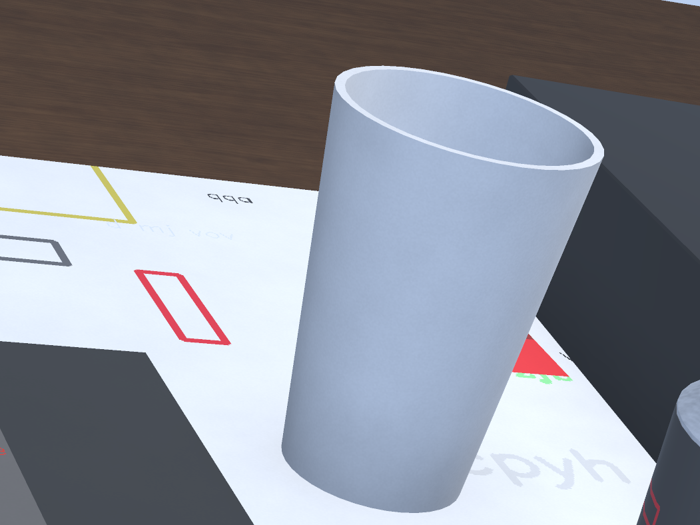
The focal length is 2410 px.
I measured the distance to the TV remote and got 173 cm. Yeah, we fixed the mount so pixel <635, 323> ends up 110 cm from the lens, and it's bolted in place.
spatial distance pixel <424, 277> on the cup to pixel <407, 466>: 8 cm
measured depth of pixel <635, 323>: 110 cm
